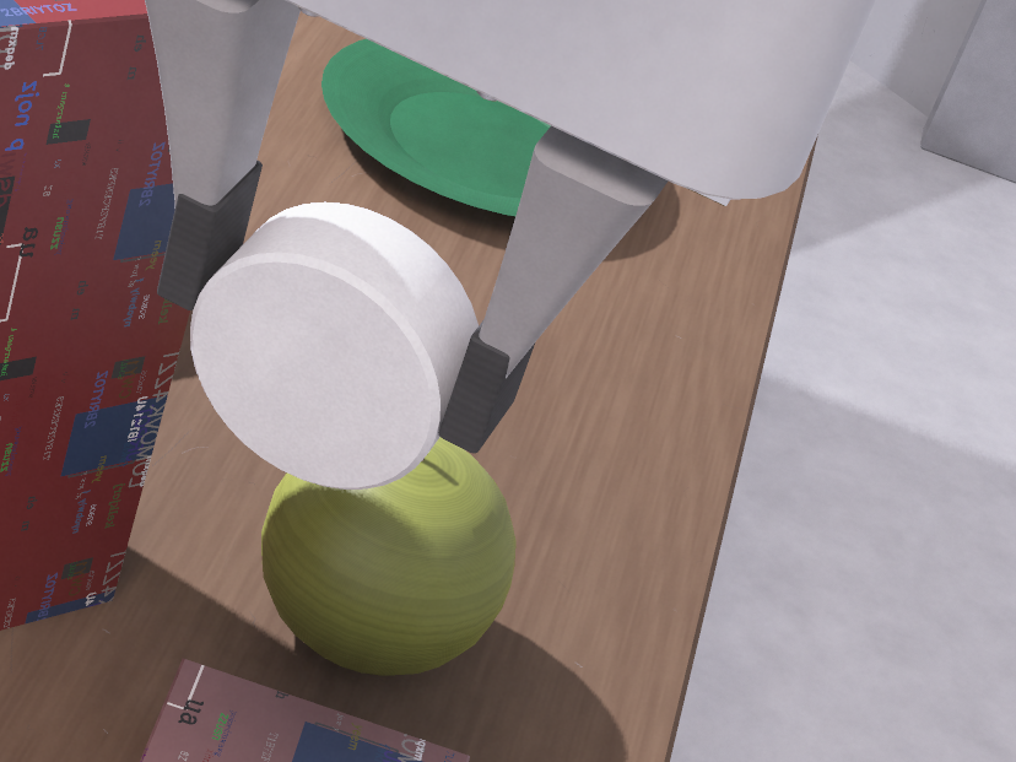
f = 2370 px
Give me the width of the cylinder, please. 2 in
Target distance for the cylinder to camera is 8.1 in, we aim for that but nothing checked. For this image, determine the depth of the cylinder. 17.4 in
